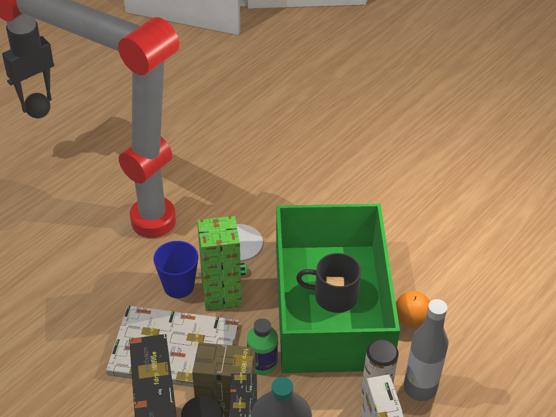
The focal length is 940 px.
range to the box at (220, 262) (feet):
5.5
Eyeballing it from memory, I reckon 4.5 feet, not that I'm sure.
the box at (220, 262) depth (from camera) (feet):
5.5
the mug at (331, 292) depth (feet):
5.7
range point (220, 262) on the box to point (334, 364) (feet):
0.9
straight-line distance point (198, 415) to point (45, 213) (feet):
2.1
